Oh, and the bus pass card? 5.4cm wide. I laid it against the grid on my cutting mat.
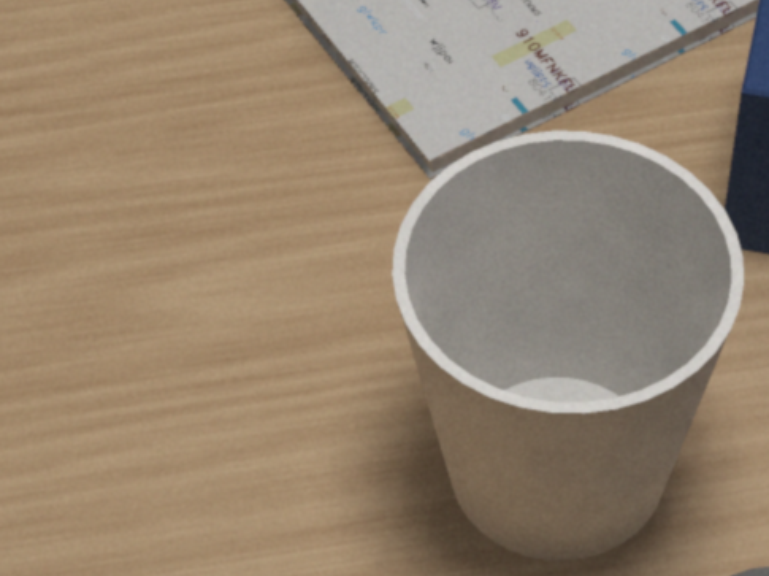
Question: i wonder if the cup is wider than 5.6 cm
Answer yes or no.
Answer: yes

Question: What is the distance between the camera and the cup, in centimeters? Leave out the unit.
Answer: 63

